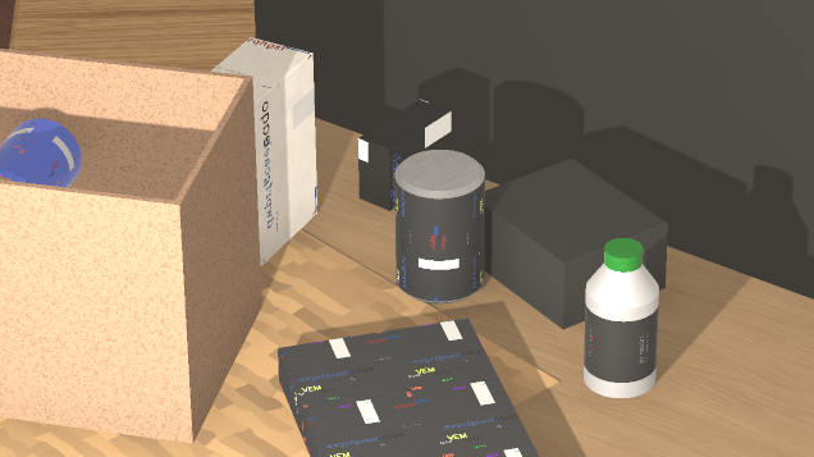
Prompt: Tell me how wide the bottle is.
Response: 6 centimeters

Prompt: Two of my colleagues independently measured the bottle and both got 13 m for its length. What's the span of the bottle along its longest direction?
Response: About 13 centimeters, going by the photo. Is 13 m a typo?

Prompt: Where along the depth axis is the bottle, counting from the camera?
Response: 253 centimeters

